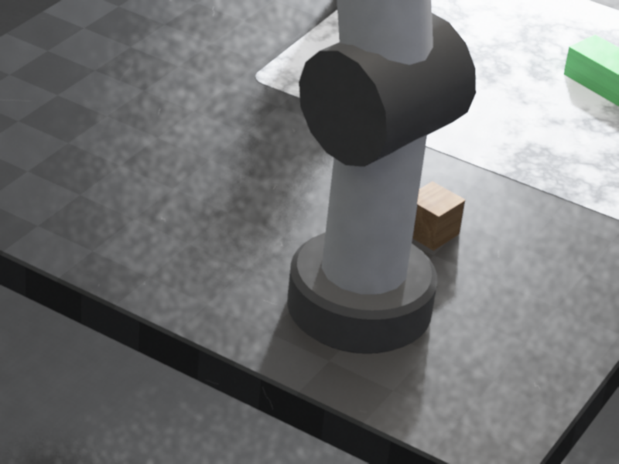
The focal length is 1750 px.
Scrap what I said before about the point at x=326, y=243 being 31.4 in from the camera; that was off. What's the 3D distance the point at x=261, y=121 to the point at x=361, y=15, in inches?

~12.8 in

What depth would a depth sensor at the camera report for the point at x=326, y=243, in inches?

~42.9 in

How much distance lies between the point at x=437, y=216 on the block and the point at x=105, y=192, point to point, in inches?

~9.1 in

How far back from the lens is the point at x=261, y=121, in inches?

~51.1 in

